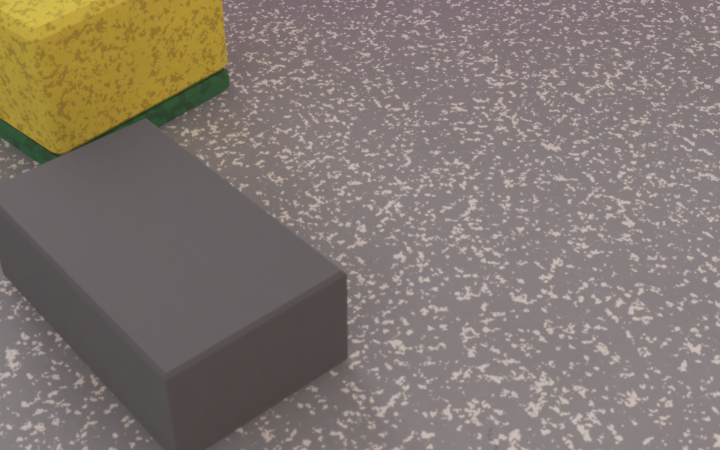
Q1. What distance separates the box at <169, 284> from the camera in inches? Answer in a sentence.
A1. It's 7.7 inches away.

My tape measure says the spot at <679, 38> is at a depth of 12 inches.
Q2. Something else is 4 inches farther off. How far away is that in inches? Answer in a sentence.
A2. Going by the figure you gave, it's 16 inches.

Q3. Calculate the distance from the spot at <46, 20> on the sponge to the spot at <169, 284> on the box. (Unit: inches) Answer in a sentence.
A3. It comes to 3 inches.

